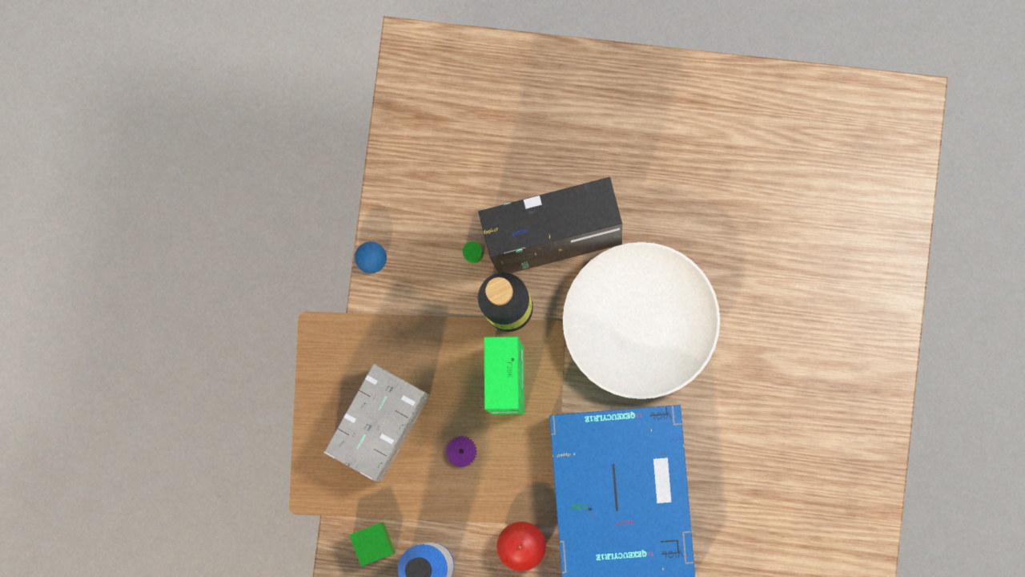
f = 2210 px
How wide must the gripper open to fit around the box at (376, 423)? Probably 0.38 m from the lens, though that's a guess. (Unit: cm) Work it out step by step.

Distance from the camera ≈ 265.9 cm
Endpoints: (348, 408), (404, 439)
Apparent span = √((404 − 348)² + (439 − 408)²) = 64 px
Real span = distance from the camera × apparent span / focal length = 265.9 × 64 / 2210 = 7.7 cm
